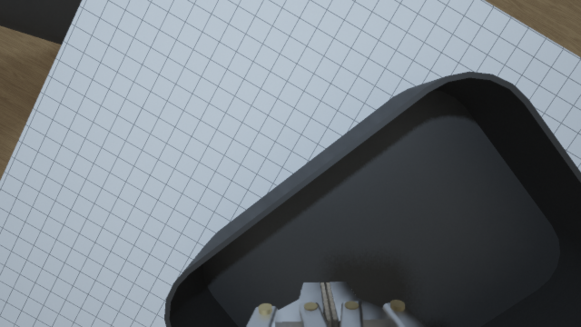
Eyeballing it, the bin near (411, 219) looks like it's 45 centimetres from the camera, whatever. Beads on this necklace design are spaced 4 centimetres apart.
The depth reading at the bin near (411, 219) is 27 centimetres.
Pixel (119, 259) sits 29 centimetres from the camera.
